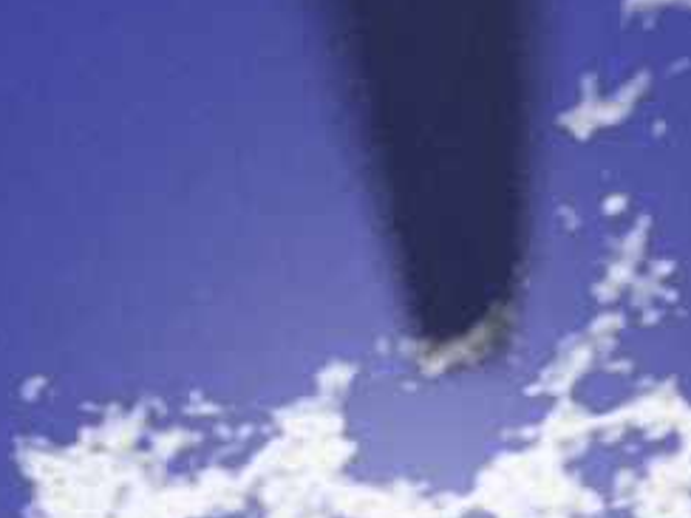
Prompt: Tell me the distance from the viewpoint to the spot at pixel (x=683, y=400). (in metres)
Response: 0.111 m

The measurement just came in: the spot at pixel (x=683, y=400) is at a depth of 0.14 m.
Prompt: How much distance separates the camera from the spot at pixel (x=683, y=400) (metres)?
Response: 0.14 m

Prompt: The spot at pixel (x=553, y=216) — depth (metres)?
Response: 0.124 m

